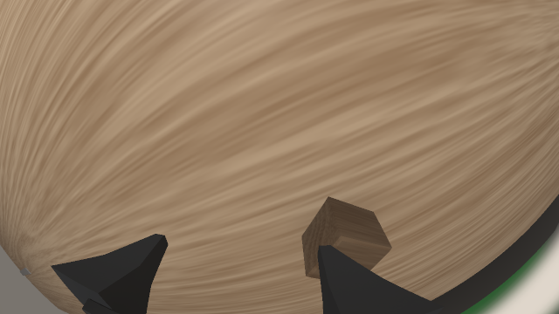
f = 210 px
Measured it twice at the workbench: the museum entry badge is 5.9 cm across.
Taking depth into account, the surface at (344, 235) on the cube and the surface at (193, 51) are 10.5 cm apart.
